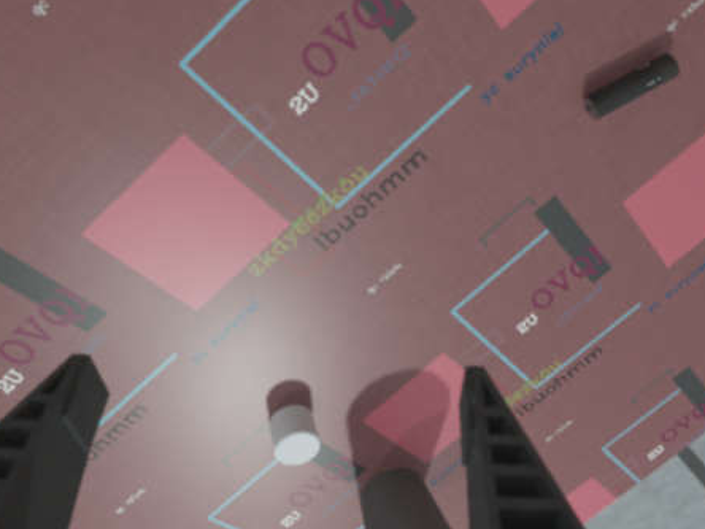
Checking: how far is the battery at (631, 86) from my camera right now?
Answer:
Approximately 344 mm
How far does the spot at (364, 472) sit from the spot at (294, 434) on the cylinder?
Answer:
Approximately 96 mm
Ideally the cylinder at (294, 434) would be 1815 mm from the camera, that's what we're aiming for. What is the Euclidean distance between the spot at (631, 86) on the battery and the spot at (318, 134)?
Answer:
Approximately 168 mm
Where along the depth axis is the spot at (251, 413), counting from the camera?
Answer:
Approximately 419 mm
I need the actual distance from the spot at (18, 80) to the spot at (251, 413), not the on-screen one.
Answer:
Approximately 232 mm
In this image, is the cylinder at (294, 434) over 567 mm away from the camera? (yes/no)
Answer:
No
